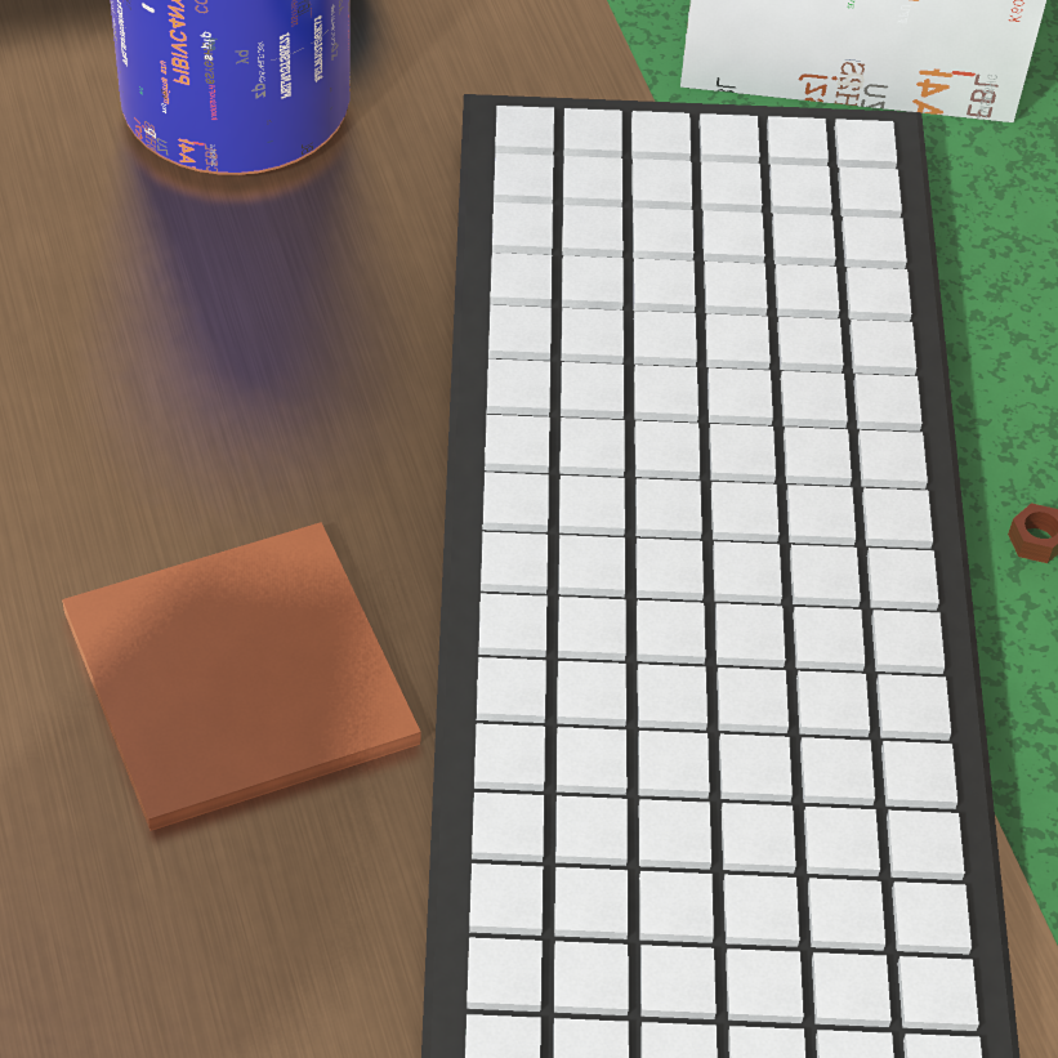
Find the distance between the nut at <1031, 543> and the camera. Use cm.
65.6 cm
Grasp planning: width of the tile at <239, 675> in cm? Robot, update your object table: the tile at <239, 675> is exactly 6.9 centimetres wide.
6.9 cm
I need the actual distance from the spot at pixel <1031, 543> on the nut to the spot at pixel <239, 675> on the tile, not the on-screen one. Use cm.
20.3 cm
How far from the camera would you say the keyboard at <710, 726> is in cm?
61.6 cm
